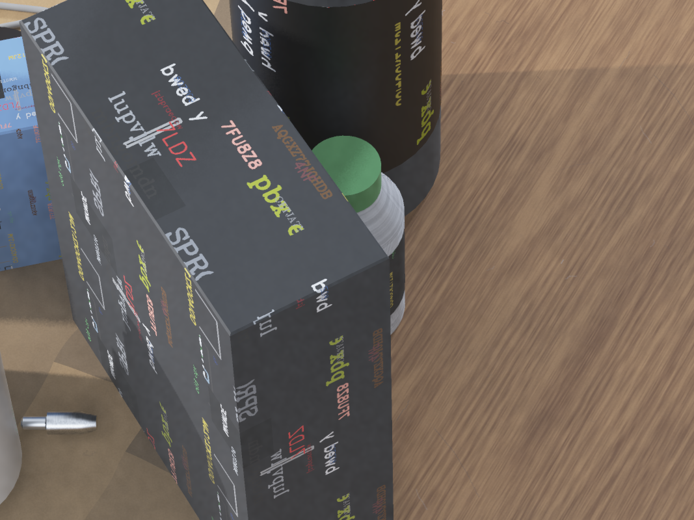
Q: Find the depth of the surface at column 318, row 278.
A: 98.7 cm.
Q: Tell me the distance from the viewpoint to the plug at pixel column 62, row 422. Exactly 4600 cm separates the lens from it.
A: That 4600 cm doesn't fit this picture. I'd estimate 118.2 cm.
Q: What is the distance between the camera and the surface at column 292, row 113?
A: 117.9 cm.
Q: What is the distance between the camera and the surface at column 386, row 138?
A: 119.5 cm.
